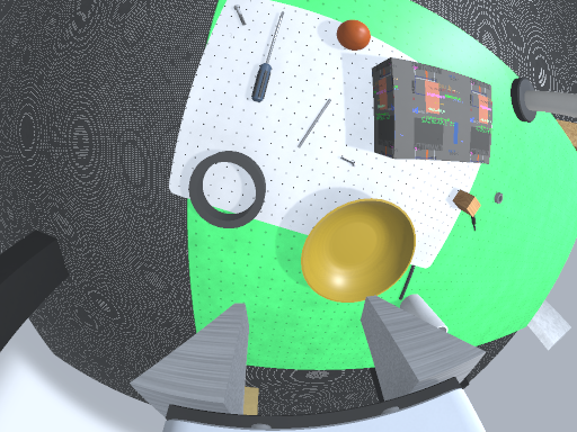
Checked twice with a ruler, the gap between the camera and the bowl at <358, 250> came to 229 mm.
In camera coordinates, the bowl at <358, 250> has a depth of 229 mm.
